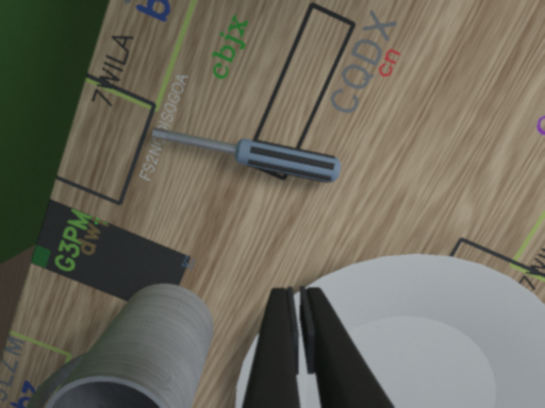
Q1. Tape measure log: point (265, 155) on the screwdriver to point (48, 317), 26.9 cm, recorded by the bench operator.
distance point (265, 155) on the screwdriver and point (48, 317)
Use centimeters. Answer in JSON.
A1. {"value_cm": 26.9}

